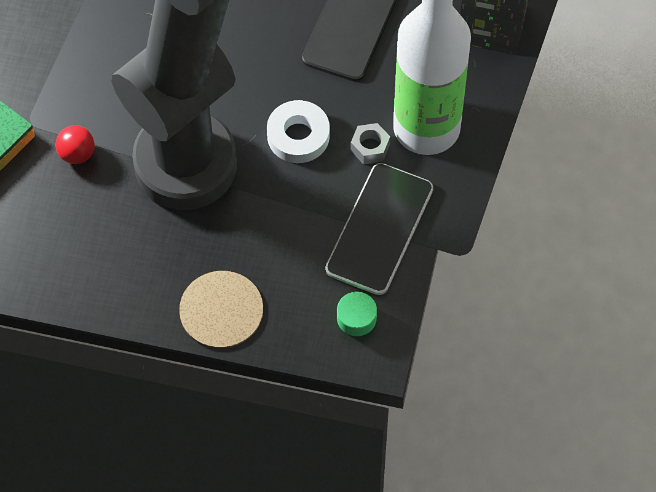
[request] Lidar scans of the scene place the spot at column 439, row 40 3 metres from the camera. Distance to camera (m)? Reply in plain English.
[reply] You said it's 3 metres.
